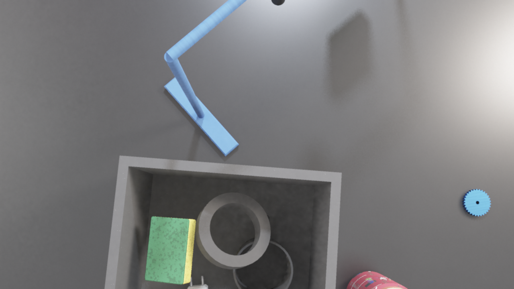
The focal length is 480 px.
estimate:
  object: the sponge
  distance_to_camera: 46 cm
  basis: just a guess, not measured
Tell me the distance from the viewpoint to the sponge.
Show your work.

Physical span ≈ 8.9 cm
Opposite edges: (167, 282), (173, 218)
Span in pixels = √((173 − 167)² + (282 − 218)²) = 64 px
Depth = focal length × physical span / span in pixels = 480 × 8.9 / 64 = 66.8 cm
